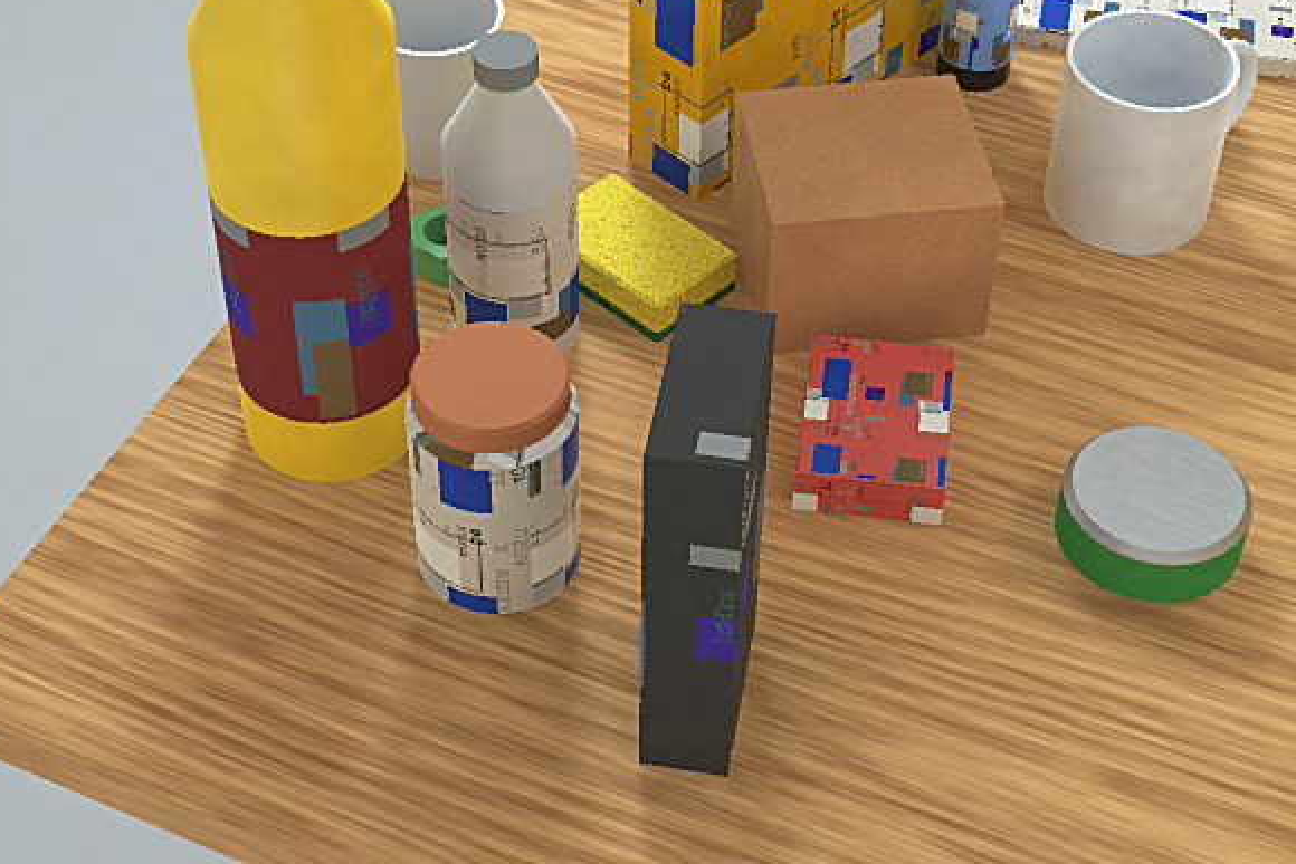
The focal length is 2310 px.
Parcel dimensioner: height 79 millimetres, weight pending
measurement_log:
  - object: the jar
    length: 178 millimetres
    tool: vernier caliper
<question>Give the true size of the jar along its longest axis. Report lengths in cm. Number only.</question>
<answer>17.8</answer>
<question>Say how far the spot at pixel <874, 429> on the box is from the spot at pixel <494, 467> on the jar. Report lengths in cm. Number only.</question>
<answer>28.3</answer>
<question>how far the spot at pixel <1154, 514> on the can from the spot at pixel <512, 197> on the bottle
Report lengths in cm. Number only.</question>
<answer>43.8</answer>
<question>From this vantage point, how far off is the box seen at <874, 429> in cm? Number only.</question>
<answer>146.3</answer>
